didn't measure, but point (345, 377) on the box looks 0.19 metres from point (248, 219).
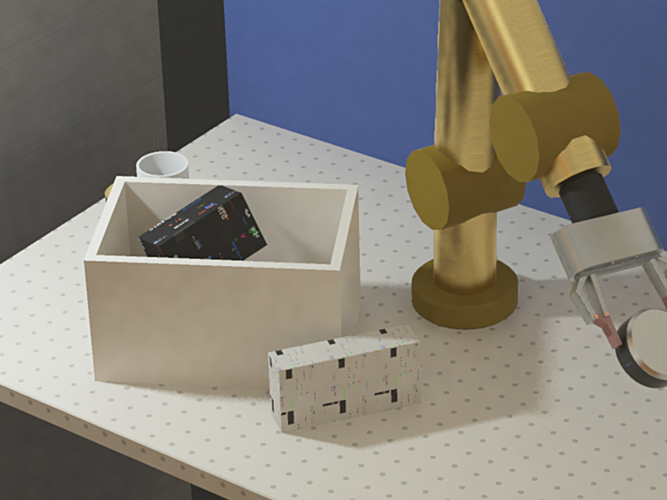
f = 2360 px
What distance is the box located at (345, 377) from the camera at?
Roughly 2.72 metres.
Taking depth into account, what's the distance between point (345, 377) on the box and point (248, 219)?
Roughly 0.24 metres.
